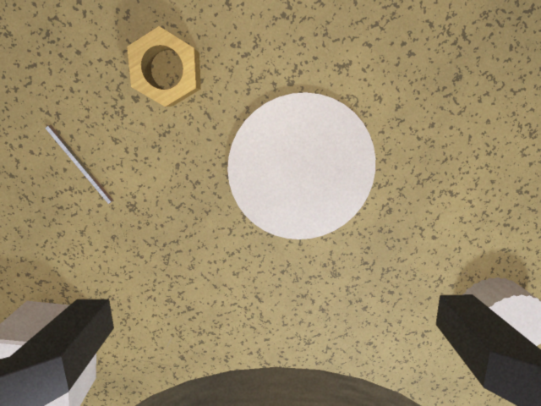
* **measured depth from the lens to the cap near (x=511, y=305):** 20.9 cm
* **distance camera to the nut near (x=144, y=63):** 16.9 cm
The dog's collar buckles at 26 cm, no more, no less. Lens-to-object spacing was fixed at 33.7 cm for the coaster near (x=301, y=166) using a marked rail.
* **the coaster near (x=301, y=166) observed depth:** 33.7 cm
